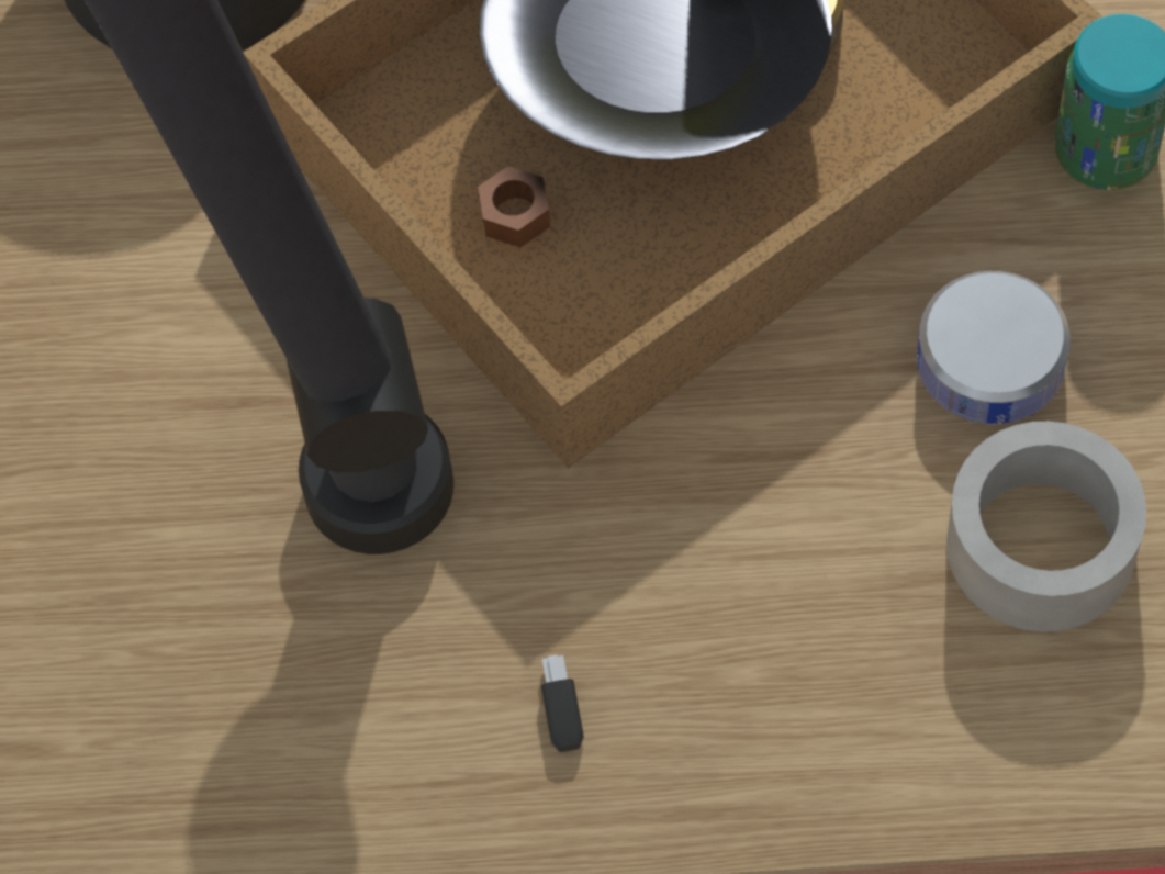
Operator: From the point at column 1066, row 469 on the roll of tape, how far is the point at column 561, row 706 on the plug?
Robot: 0.31 m
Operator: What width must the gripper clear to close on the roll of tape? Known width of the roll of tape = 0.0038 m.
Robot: I think there's been a mix-up: it looks like 0.1 m, not 0.0038 m.
